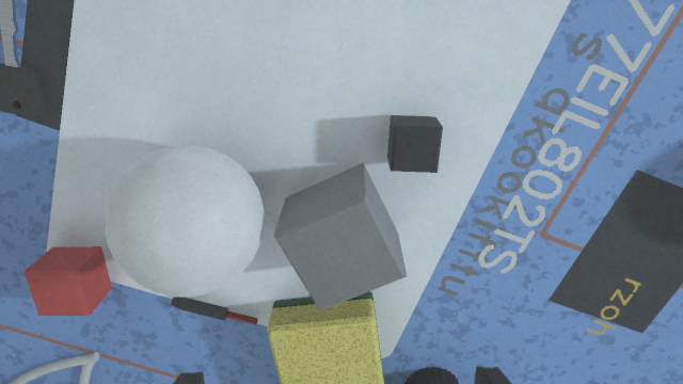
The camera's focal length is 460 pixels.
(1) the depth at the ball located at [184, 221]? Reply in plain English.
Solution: The depth is 172mm.
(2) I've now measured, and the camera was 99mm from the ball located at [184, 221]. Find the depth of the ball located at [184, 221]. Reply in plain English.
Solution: That's 99mm.
